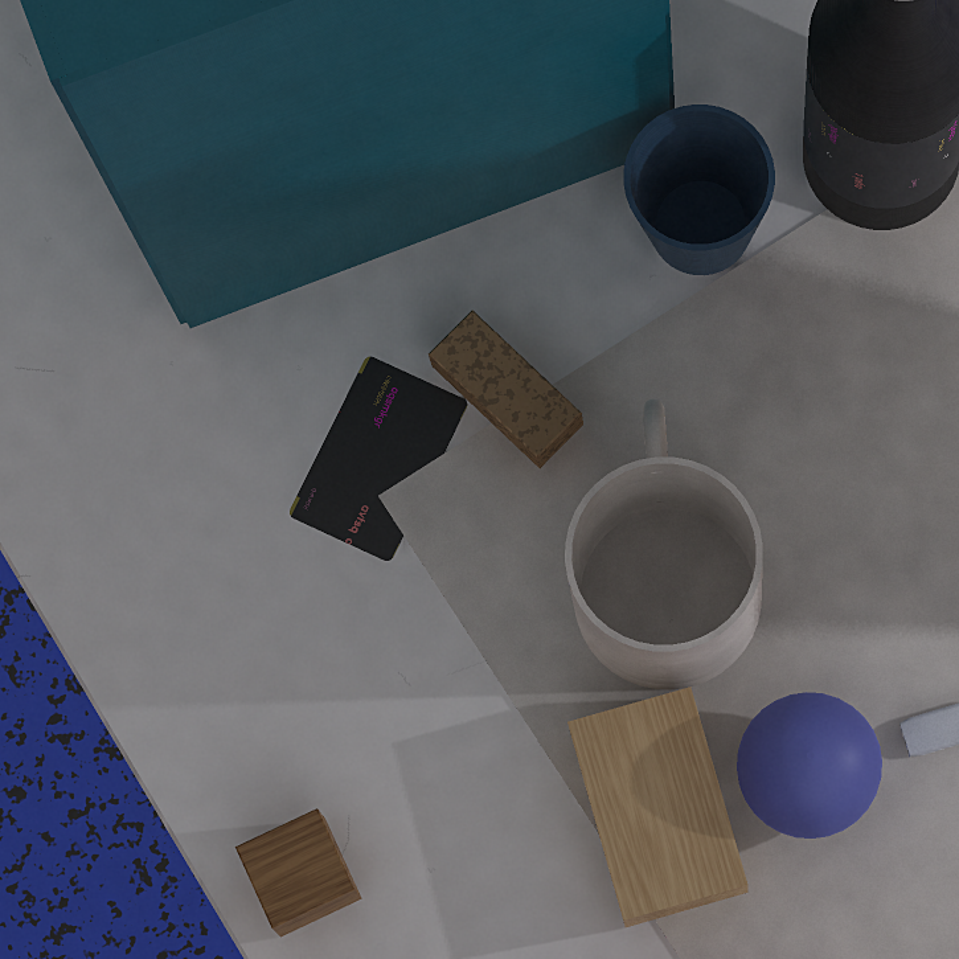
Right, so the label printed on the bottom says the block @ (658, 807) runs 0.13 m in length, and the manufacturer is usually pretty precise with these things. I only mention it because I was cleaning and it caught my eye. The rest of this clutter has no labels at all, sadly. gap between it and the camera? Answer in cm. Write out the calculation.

Real span ≈ 13.0 cm, as given
Edges: (629, 704), (687, 909)
Apparent span = sqrt((687 - 629)^2 + (909 - 704)^2) = 213 px
Focal length ≈ 4330 px
Depth = focal length * real span / apparent span = 4330 * 13.0 / 213 = 264.3 cm
